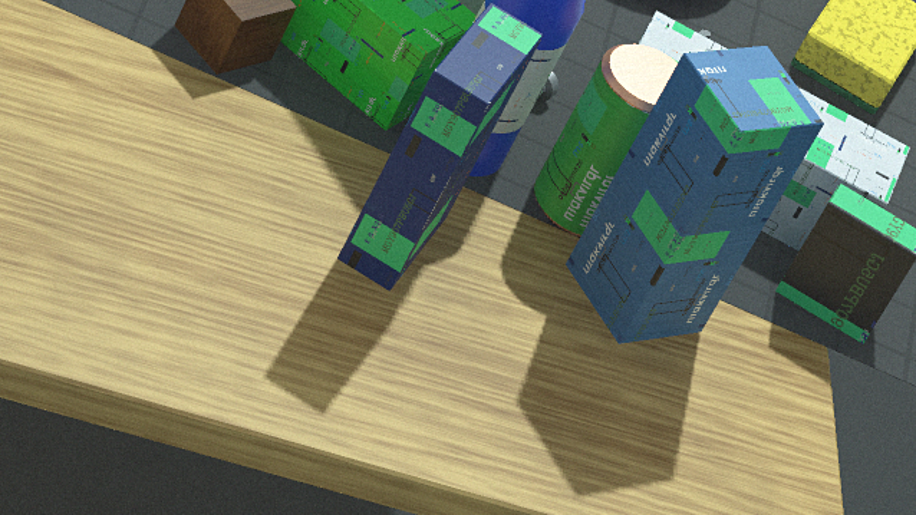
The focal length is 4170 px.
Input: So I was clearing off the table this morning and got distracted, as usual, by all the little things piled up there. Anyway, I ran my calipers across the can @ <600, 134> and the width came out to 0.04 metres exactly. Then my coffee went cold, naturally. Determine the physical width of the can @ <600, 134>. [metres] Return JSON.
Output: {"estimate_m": 0.04}
